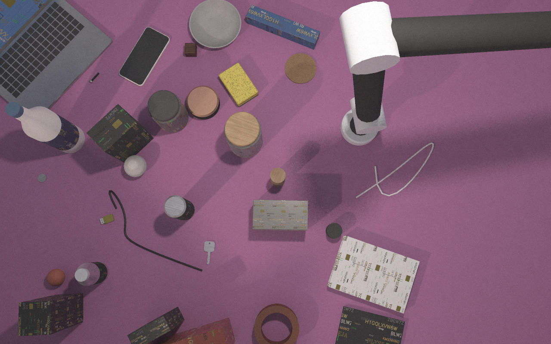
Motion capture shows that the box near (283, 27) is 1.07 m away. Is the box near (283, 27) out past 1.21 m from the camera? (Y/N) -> N
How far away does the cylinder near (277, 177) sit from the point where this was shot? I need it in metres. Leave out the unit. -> 0.99
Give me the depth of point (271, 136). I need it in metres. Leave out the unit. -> 1.07
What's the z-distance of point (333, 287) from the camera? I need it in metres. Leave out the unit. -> 1
